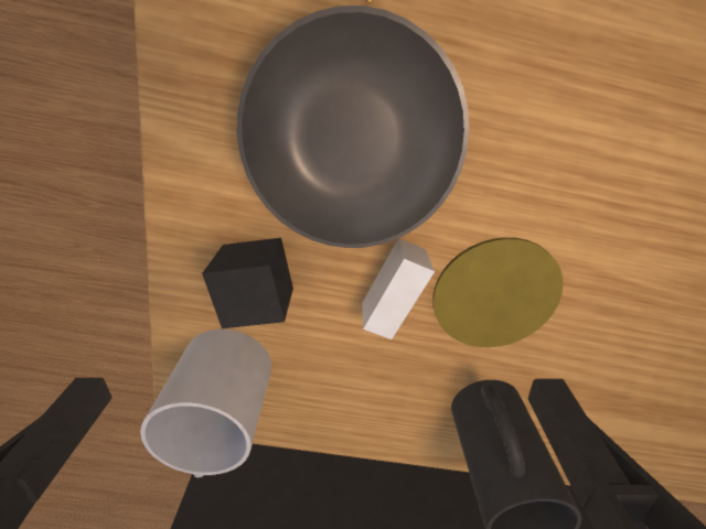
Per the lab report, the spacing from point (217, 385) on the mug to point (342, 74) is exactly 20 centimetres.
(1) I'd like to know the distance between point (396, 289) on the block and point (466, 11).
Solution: 15.4 centimetres
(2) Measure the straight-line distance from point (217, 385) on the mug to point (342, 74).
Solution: 20 centimetres
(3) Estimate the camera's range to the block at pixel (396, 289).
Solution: 23.4 centimetres
